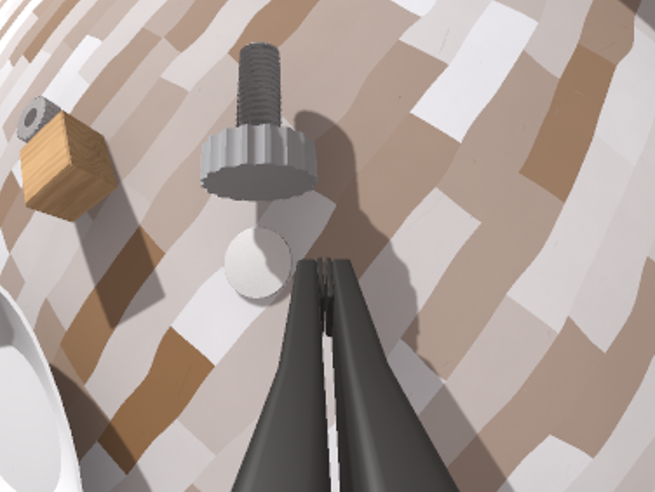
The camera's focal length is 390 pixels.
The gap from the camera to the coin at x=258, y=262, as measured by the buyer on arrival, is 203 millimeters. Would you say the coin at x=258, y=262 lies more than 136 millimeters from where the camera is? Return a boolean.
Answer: True
